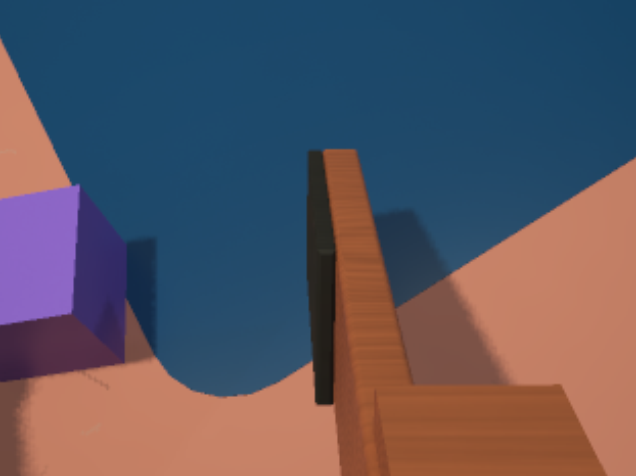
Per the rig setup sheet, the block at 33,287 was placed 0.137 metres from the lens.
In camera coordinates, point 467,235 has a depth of 0.155 metres.
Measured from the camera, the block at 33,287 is 0.137 metres away.
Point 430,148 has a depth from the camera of 0.164 metres.
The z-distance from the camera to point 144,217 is 0.168 metres.
